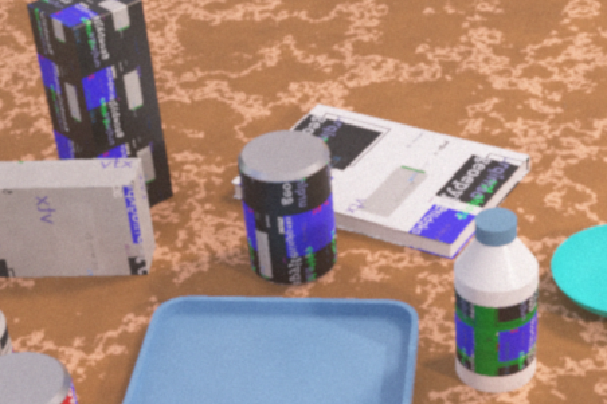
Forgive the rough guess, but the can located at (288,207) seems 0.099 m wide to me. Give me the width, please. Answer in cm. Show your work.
Depth ~ 118.9 cm
Edge pixels: (243, 211), (334, 204)
Size in the image = sqrt((334 - 243)**2 + (211 - 204)**2) = 91 px
Focal length ~ 1470 px
Actual size = depth * size in the image / focal length = 118.9 * 91 / 1470 = 7.4 cm
